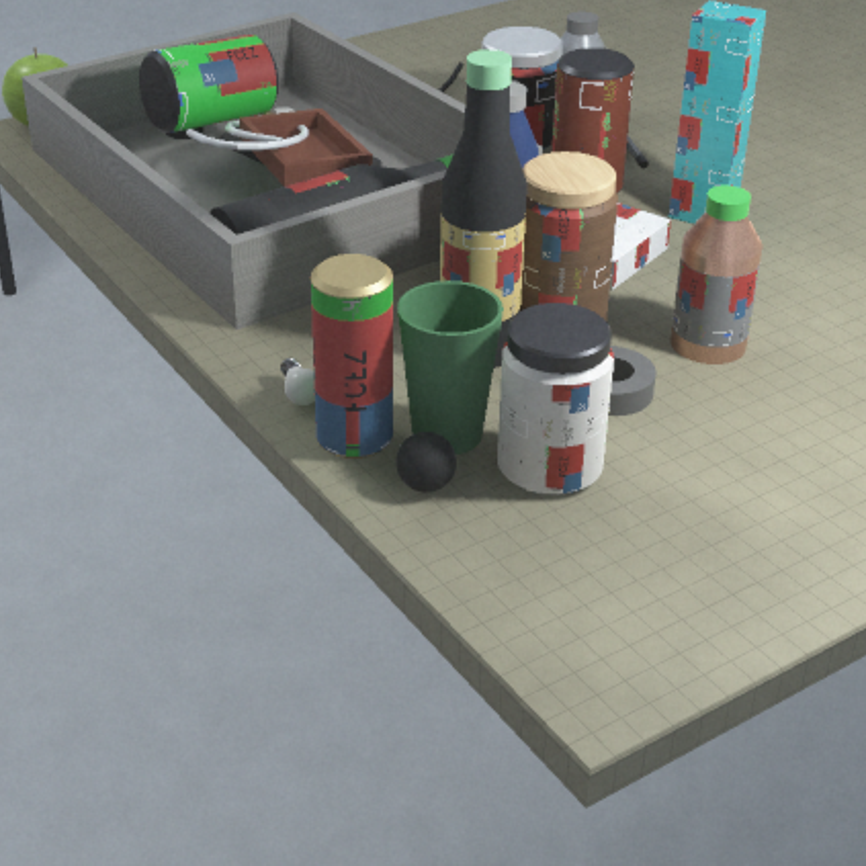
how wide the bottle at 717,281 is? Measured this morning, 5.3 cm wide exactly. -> 5.3 cm
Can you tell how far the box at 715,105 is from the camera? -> 119.8 cm
